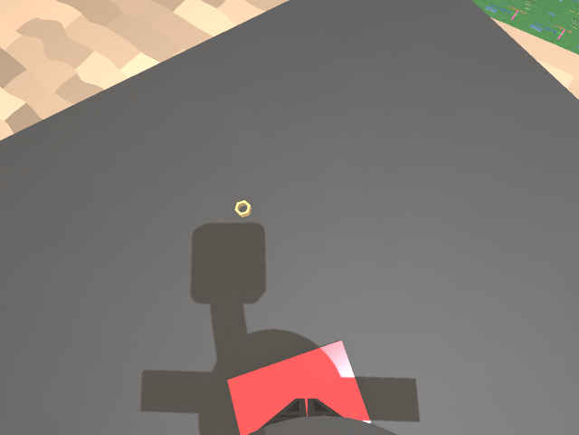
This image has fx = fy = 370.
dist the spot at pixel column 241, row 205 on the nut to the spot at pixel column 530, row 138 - 20.6 centimetres
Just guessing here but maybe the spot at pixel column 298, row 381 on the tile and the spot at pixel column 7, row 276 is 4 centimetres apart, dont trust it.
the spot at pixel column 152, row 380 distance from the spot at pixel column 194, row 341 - 3.3 centimetres
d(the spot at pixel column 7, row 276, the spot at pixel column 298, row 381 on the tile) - 21.1 centimetres
